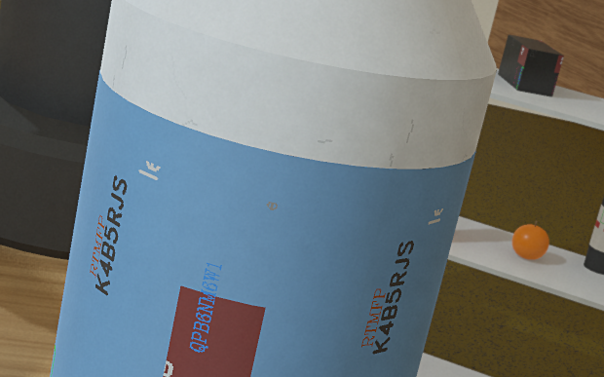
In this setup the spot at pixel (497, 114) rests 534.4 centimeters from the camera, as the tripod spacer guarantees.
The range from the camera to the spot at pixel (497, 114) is 534.4 centimeters.
